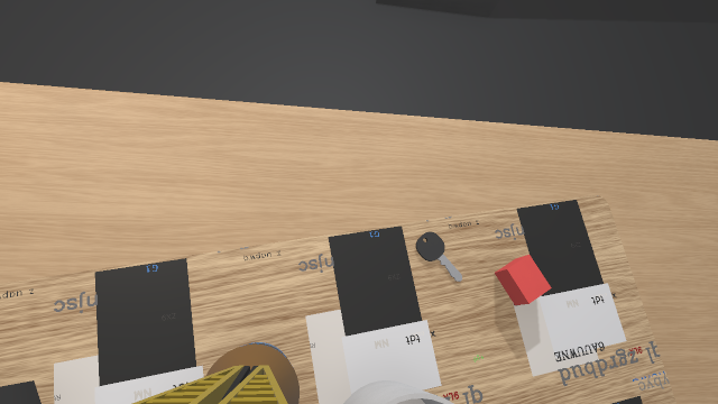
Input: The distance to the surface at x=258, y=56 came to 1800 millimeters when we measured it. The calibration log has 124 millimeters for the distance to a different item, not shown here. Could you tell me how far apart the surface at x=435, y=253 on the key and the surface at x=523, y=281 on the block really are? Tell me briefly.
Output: 100 millimeters
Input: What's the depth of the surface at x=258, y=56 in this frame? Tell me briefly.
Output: Using the given value, 1800 millimeters.
